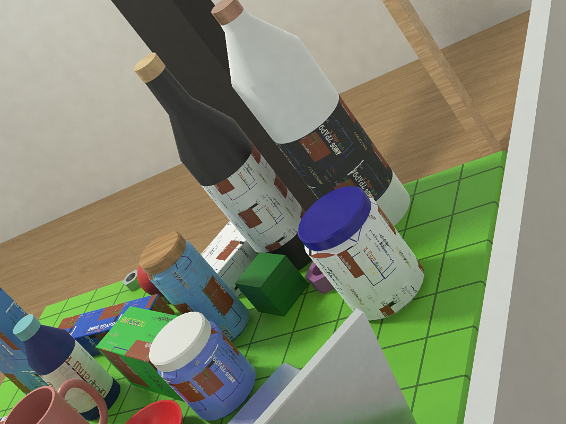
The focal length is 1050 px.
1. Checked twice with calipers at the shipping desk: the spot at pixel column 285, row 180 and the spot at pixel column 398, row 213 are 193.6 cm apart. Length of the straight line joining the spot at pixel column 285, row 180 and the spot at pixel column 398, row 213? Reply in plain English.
Taking depth into account, the spot at pixel column 285, row 180 and the spot at pixel column 398, row 213 are 193.6 cm apart.
